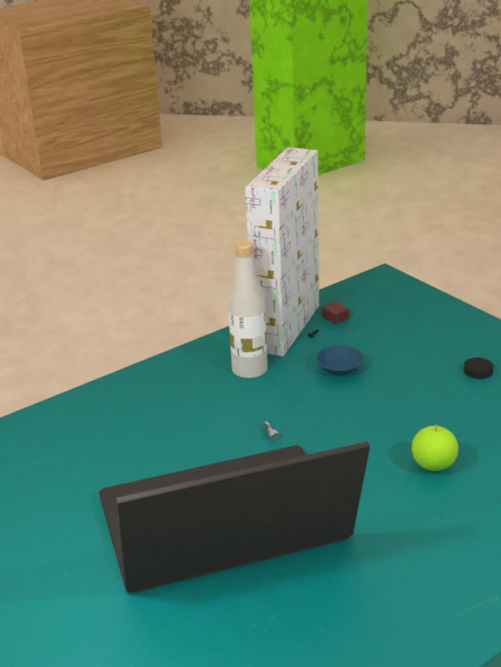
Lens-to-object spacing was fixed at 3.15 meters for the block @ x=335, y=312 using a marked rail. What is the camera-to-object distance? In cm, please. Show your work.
Distance = 315.0 cm (from the question)
Answer: 315.0 cm
